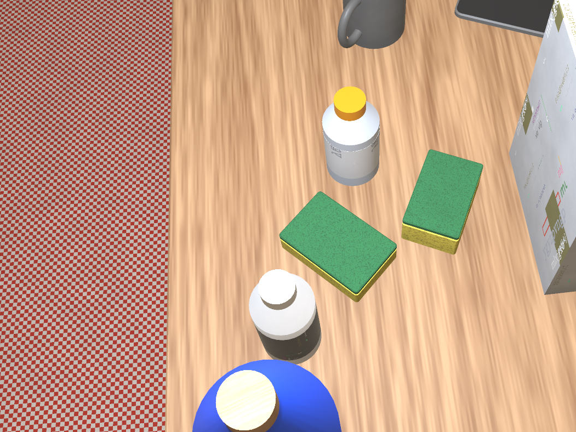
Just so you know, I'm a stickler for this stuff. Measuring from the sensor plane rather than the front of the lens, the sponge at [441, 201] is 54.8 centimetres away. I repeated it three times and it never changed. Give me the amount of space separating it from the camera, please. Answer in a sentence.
The range from the camera to the sponge at [441, 201] is 54.8 centimetres.

